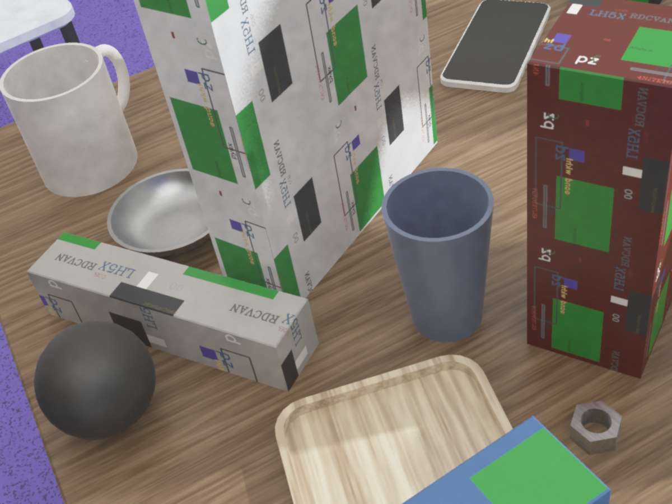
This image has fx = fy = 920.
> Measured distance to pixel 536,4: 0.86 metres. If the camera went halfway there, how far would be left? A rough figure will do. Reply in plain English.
Going by the figure you gave, it's 0.43 metres.
